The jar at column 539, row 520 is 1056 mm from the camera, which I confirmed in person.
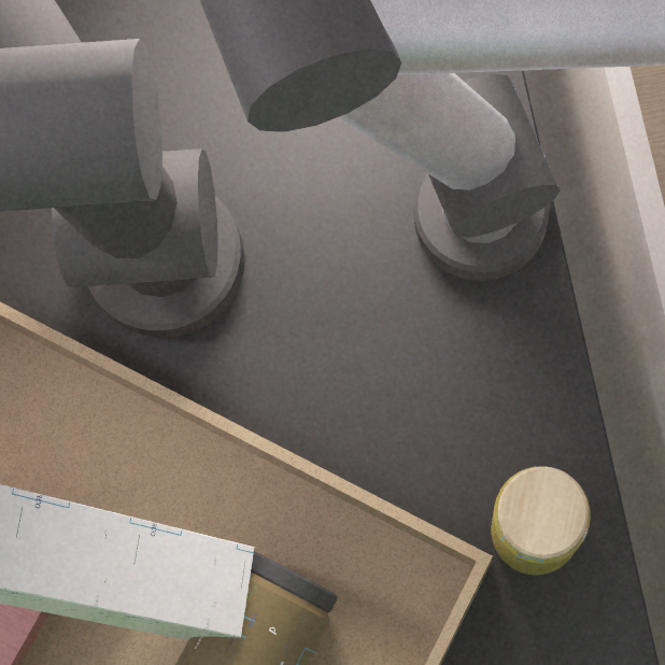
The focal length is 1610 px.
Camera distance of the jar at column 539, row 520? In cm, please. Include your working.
Depth = 105.6 cm (your figure)
Answer: 105.6 cm
